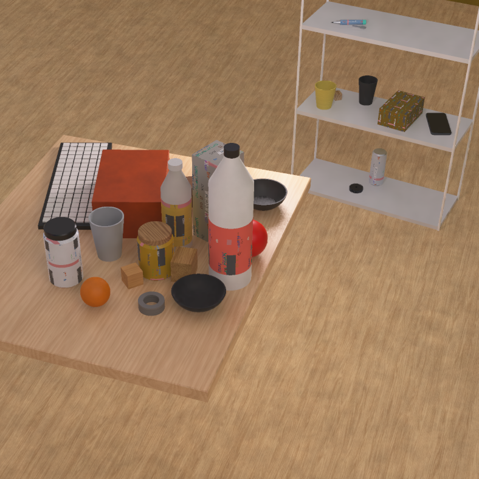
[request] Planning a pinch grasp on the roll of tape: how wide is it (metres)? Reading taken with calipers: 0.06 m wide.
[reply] 0.06 m
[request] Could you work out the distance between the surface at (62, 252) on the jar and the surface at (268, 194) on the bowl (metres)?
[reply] 0.64 m
